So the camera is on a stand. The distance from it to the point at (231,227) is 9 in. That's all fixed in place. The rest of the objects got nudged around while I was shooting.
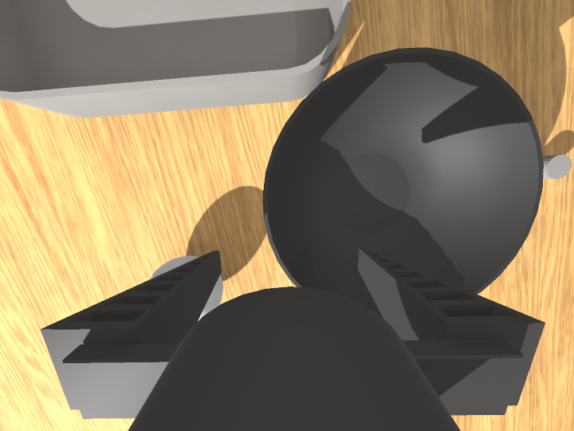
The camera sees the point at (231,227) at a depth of 9 in.
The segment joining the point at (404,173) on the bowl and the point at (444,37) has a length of 5 in.
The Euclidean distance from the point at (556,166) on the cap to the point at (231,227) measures 13 in.
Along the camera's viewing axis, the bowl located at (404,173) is 8 in out.
